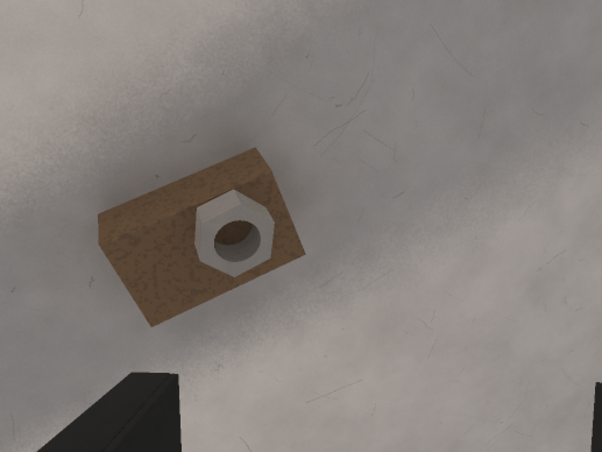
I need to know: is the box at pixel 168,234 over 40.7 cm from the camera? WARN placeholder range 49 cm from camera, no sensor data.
no
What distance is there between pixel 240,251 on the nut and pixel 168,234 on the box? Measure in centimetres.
about 3.3 cm
